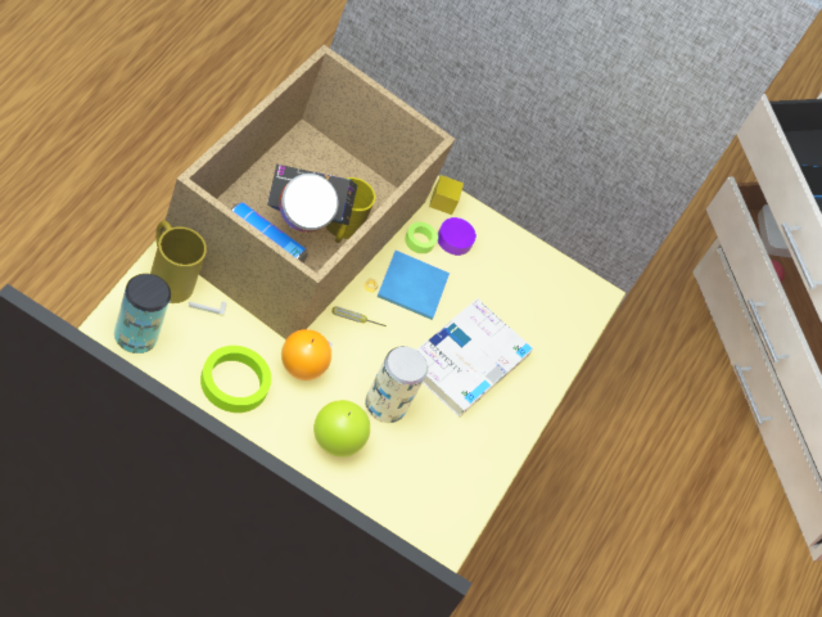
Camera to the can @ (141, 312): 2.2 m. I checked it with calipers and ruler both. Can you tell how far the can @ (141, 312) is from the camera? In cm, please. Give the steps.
Depth ≈ 220.0 cm (given)
No estimate is needed, so the answer is 220.0 cm.
